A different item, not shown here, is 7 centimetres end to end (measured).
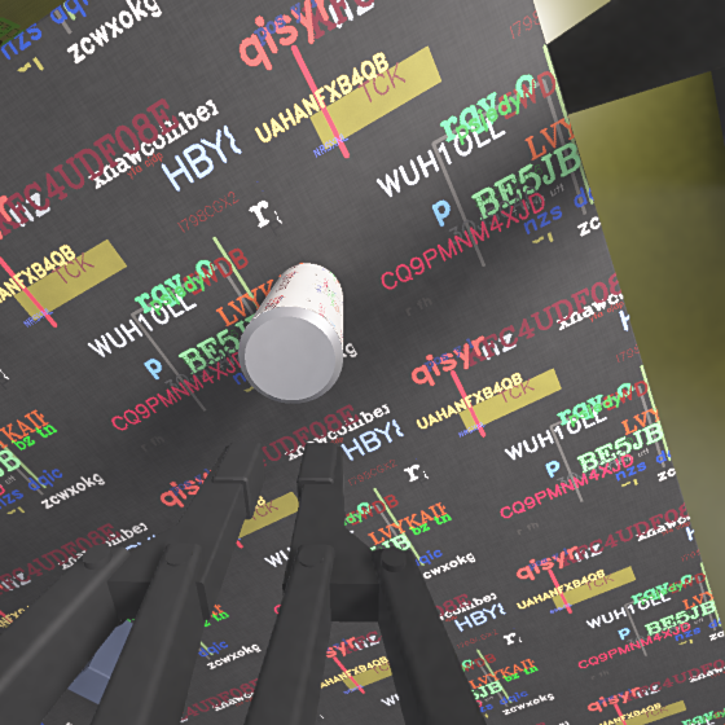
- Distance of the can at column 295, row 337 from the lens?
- About 21.7 centimetres
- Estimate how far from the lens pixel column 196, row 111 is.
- About 29.6 centimetres
